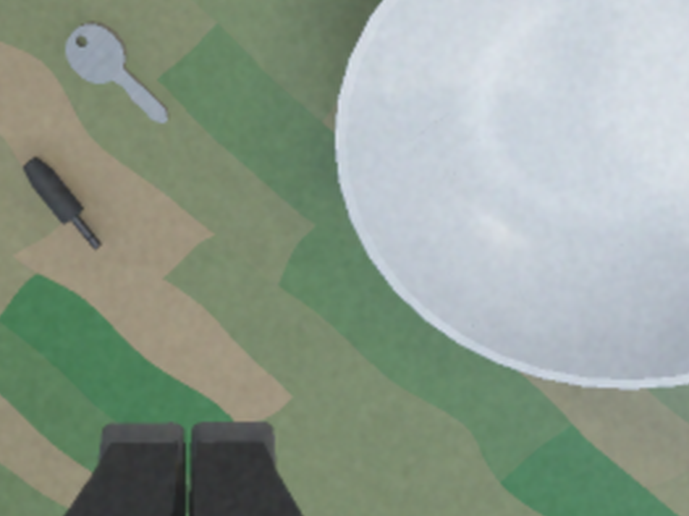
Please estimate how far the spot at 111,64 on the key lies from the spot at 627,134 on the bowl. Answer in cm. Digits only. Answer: 15.7
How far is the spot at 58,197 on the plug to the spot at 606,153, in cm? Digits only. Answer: 17.6
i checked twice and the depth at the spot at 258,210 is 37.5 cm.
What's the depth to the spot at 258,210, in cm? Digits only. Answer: 37.5
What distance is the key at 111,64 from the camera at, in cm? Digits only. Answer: 35.4
